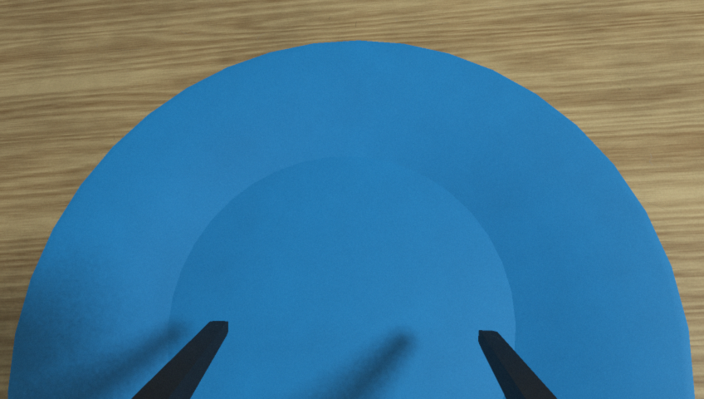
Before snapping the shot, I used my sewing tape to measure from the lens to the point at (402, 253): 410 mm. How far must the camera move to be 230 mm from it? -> 180 mm
